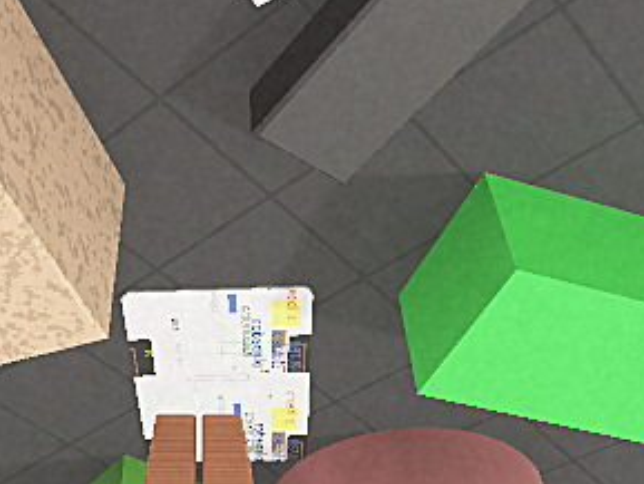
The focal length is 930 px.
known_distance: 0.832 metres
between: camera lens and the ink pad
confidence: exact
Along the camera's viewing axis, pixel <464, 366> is 0.236 metres out.
